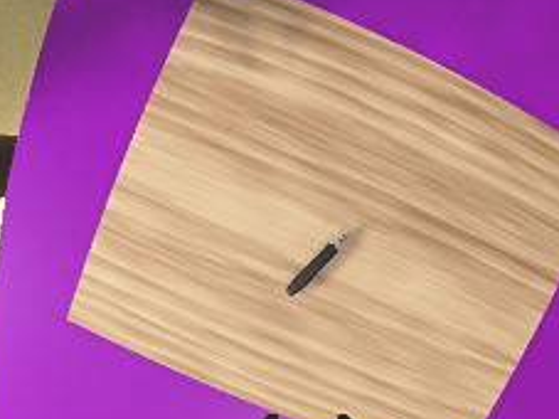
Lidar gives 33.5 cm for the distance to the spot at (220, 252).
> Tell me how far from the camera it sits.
33.5 cm
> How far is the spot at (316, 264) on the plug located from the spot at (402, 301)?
6.4 cm
